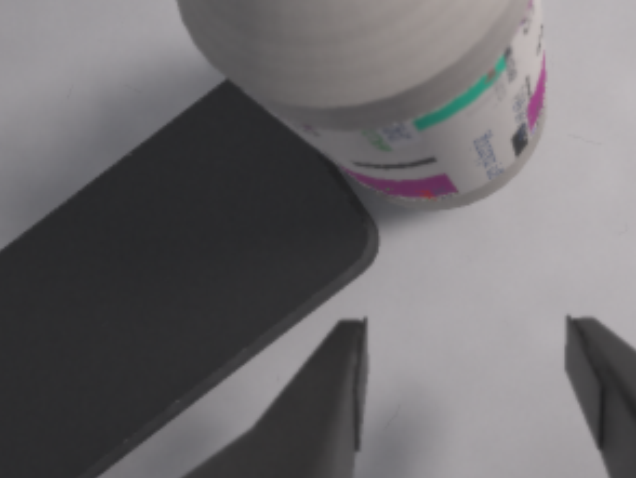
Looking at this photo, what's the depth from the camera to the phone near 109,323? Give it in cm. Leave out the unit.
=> 21.7
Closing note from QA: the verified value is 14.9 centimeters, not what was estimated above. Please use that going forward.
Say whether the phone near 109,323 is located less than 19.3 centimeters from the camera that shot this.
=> Yes.
